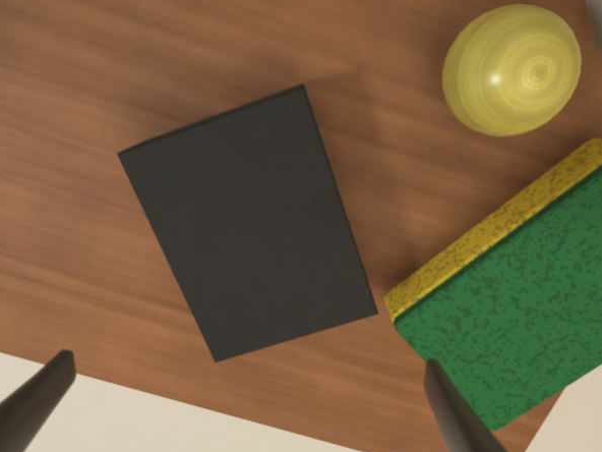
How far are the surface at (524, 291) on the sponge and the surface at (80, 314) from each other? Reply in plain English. It comes to 19.3 cm.
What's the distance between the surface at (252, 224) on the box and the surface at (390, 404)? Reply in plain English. It comes to 12.6 cm.
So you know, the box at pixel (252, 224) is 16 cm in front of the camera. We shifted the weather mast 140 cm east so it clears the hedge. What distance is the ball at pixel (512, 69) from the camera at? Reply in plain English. That's 13.3 cm.
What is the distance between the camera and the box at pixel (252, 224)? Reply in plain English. The camera is 16 cm from the box at pixel (252, 224).
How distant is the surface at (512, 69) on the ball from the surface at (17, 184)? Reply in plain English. 18.7 cm
